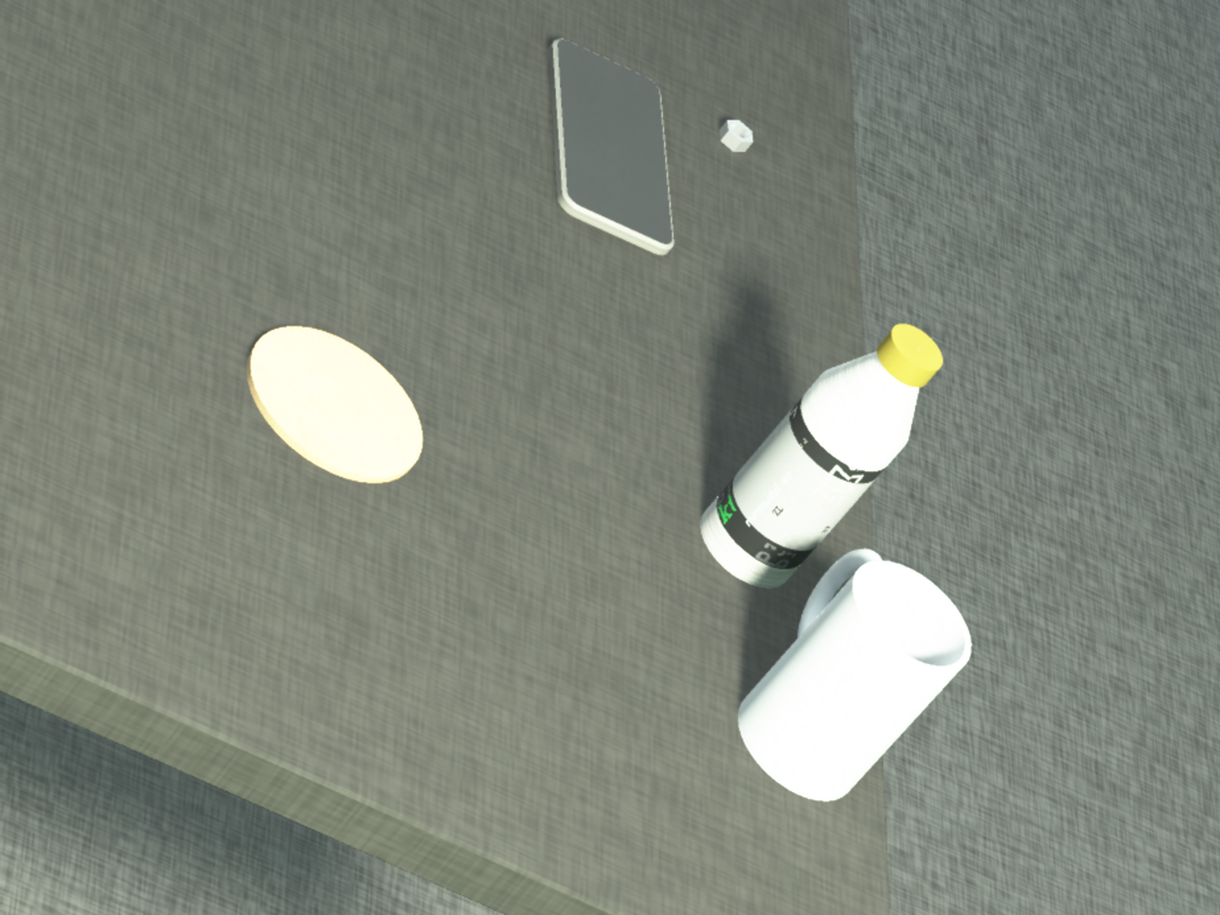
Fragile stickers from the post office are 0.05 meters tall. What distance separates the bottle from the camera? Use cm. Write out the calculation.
Real size ~ 16.0 cm
Opposite edges: (725, 568), (927, 335)
Size in pixels = sqrt((927 - 725)**2 + (568 - 335)**2) = 308 px
Focal length ~ 5360 px
Depth = focal length * real size / size in pixels = 5360 * 16.0 / 308 = 278.4 cm
